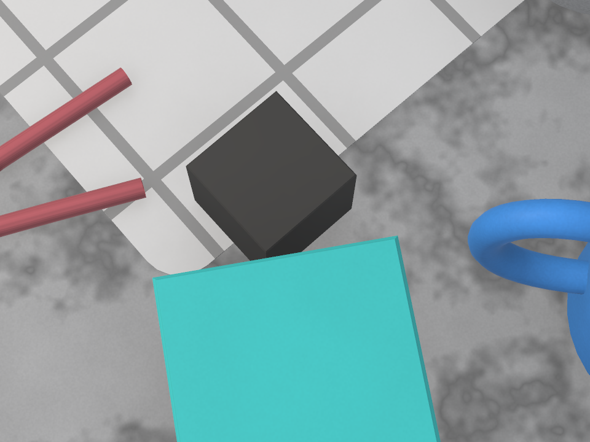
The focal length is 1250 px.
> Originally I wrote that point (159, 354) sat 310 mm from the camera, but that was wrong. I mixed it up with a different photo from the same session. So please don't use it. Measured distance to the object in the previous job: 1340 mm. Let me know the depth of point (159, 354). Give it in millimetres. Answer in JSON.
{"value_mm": 374}
